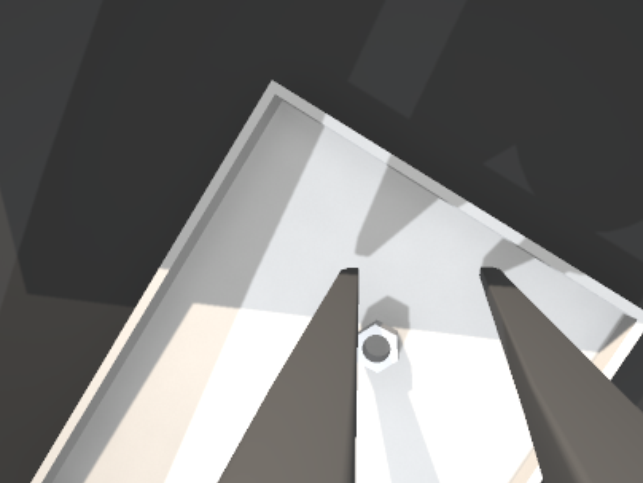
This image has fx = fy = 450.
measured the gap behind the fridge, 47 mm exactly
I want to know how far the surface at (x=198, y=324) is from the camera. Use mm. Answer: ~157 mm
